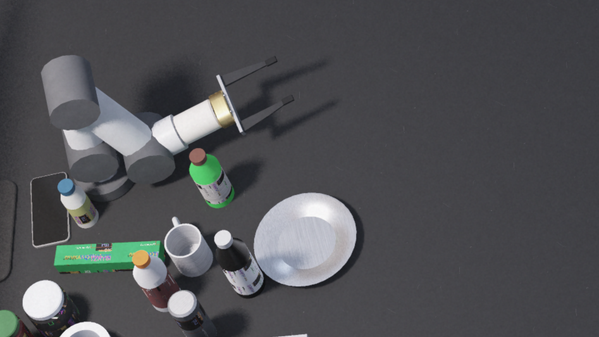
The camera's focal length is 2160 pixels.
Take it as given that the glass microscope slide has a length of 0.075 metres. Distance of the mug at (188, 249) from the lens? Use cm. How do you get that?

Real size ~ 9.8 cm
Endpoints: (174, 227), (203, 273)
Apparent size = sqrt((203 - 174)**2 + (273 - 227)**2) = 54 px
Distance = focal length * real size / apparent size = 2160 * 9.8 / 54 = 392.0 cm
